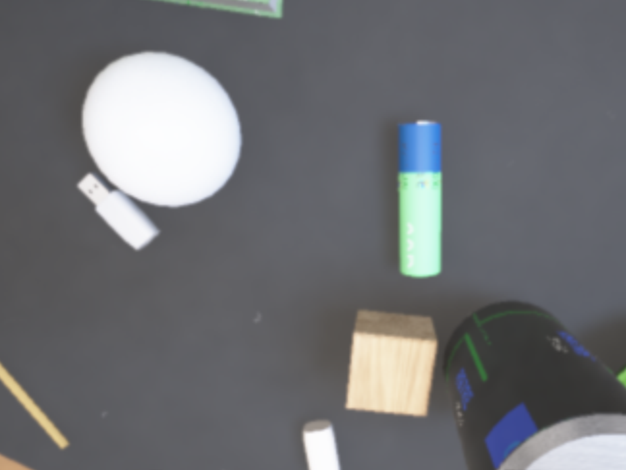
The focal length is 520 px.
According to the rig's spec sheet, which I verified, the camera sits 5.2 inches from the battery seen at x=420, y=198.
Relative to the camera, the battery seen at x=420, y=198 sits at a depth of 5.2 inches.
